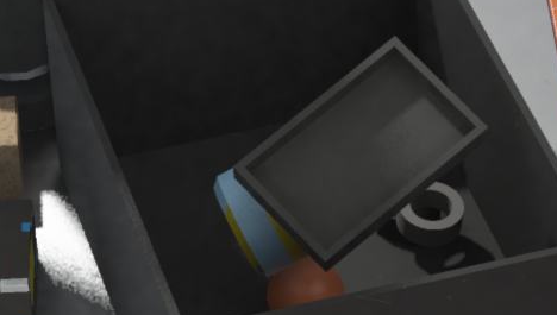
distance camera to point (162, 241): 2.53 meters
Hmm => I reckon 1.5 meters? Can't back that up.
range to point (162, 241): 2.53 meters
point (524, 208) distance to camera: 2.42 meters
